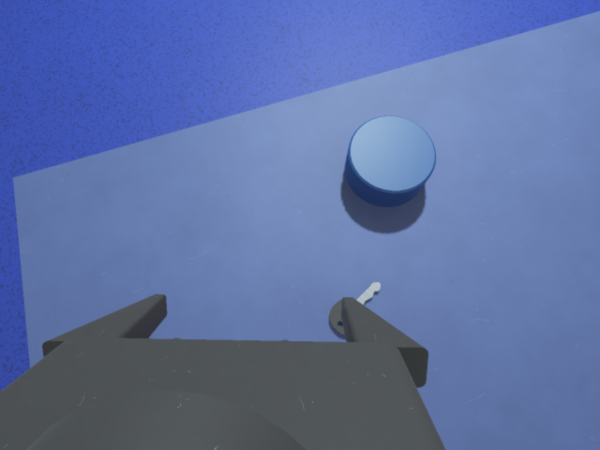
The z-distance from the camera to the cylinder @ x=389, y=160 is 27.1 centimetres.
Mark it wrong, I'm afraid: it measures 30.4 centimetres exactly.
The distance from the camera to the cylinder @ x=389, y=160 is 30.4 centimetres.
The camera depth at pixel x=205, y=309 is 30.2 centimetres.
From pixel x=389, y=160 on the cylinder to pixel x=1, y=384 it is 35.1 centimetres.
